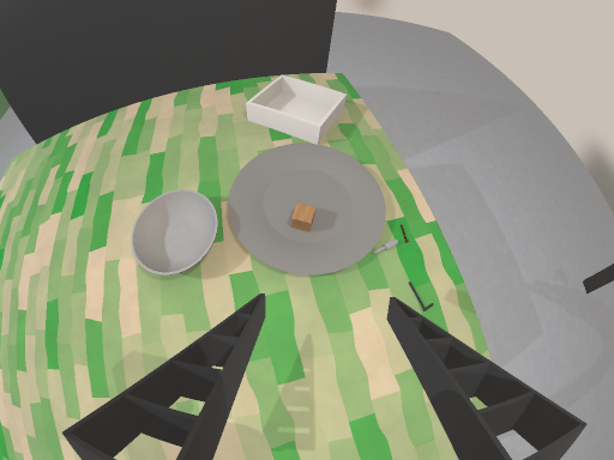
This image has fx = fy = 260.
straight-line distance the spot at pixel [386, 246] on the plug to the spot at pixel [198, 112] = 16.7 inches
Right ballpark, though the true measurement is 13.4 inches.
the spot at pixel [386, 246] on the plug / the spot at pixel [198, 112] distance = 13.4 inches
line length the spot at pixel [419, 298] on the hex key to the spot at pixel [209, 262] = 8.4 inches
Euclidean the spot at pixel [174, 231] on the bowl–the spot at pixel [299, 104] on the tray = 10.5 inches
